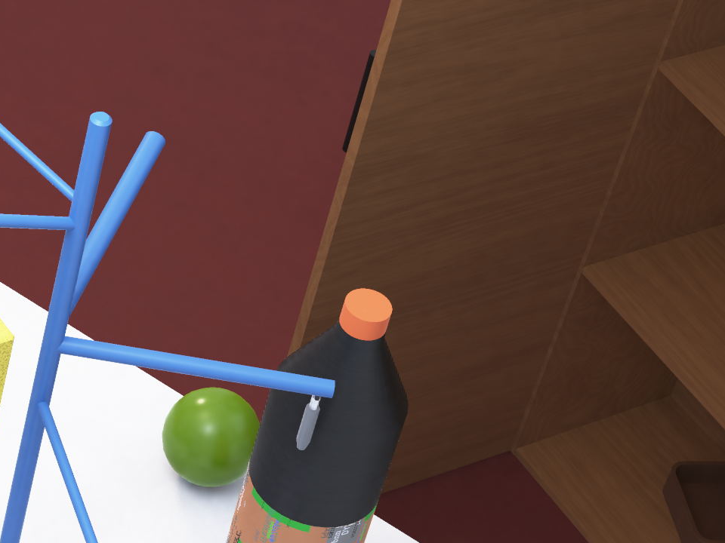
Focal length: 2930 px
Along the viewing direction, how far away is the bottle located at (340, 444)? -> 6 feet
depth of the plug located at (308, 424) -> 5.9 feet
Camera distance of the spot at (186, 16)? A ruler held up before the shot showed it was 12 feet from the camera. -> 12 feet
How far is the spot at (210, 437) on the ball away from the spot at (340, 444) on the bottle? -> 0.8 feet
